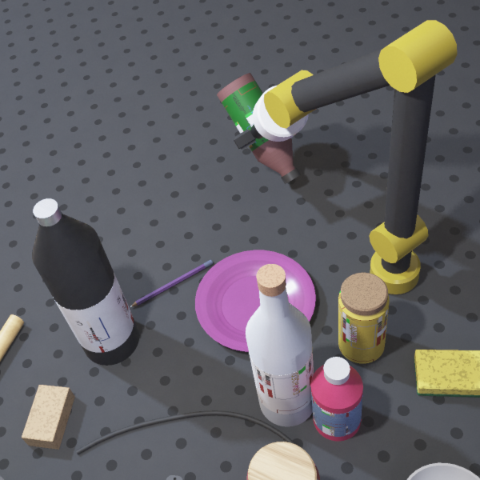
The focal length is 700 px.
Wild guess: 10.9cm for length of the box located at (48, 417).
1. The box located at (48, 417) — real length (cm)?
8.4
